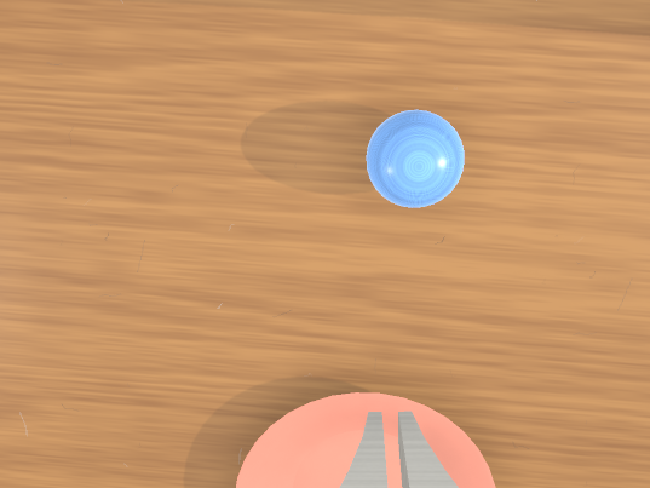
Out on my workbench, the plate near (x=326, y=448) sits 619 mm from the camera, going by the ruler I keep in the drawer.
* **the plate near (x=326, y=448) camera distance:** 619 mm
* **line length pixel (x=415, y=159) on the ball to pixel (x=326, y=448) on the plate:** 299 mm
